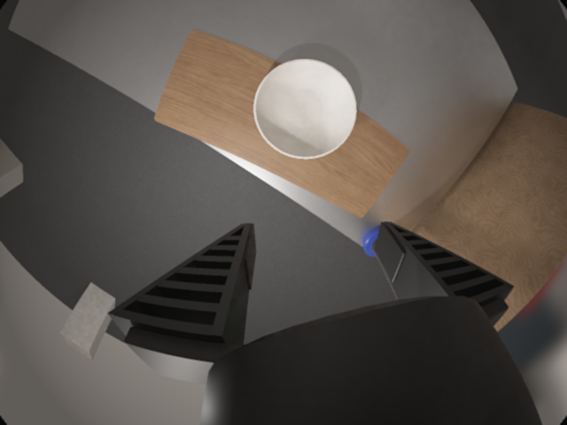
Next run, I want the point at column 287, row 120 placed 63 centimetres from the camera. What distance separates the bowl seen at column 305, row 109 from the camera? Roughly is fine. The bowl seen at column 305, row 109 has a depth from the camera of 38 centimetres.
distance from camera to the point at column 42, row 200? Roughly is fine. In camera coordinates, the point at column 42, row 200 has a depth of 126 centimetres.
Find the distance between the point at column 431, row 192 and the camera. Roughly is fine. Measured from the camera, the point at column 431, row 192 is 48 centimetres away.
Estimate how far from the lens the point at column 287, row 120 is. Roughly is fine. The camera depth at the point at column 287, row 120 is 39 centimetres.
